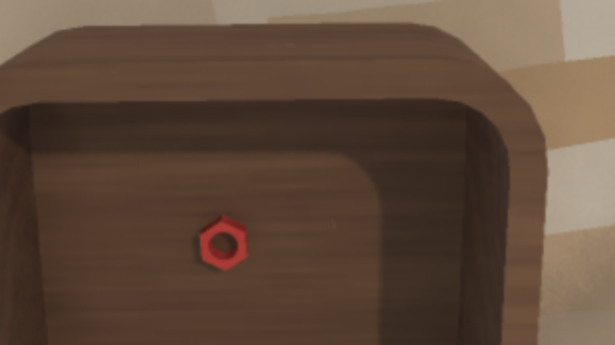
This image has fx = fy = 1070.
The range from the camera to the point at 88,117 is 9 in.
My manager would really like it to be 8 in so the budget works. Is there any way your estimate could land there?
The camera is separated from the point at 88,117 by 9 in.
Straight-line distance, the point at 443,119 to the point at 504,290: 2 in.
